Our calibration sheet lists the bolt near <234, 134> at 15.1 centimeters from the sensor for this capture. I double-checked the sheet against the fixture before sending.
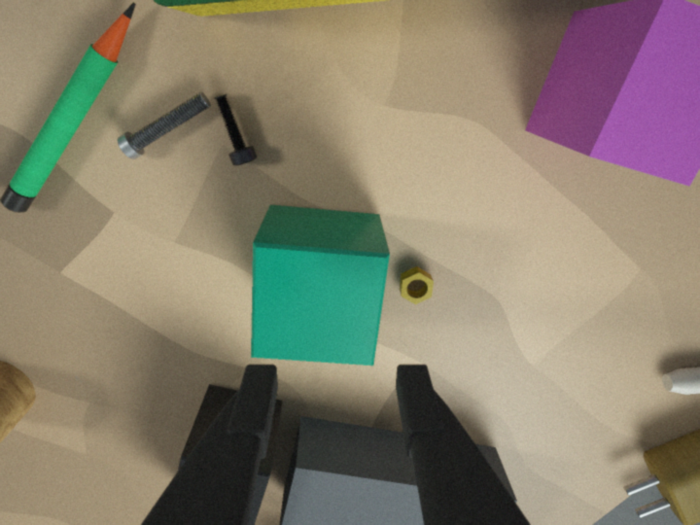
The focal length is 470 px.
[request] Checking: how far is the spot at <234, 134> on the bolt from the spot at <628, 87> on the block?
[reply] 11 centimeters
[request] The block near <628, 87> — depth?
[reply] 11.1 centimeters
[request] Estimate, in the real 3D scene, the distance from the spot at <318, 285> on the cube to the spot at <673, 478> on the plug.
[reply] 17.9 centimeters
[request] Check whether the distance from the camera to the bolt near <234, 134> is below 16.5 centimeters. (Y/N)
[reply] Y
